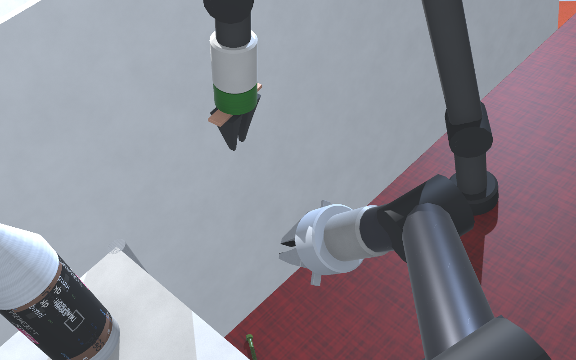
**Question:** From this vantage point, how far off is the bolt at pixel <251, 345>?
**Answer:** 85.8cm

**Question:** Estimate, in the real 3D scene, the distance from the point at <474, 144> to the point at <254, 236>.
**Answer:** 56.3cm

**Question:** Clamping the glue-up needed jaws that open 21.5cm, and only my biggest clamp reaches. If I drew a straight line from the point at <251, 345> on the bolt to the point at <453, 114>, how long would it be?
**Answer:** 43.8cm

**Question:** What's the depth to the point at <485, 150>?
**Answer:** 82.8cm

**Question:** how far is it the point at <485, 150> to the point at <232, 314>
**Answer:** 71cm

